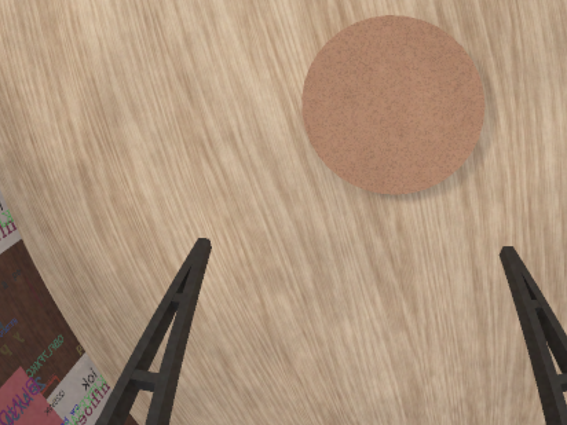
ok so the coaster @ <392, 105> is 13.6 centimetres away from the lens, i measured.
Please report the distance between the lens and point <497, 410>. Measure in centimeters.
It's 19.2 cm away.
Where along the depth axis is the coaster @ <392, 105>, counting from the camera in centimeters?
That's given as 13.6 cm.
